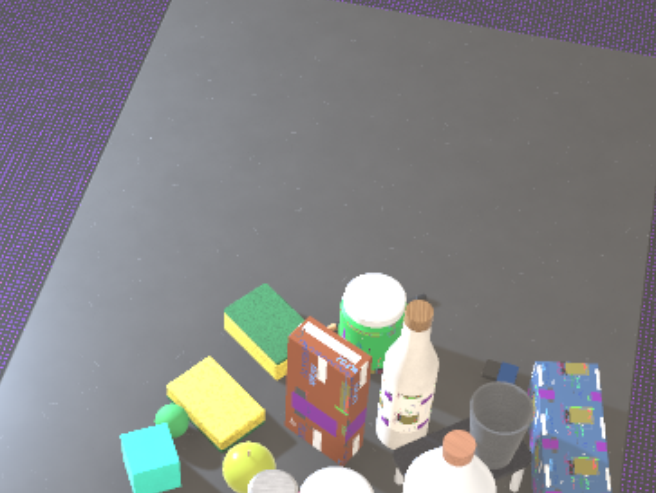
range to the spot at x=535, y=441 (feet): 5
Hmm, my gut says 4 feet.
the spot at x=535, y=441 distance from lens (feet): 5
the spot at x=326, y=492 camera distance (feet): 5
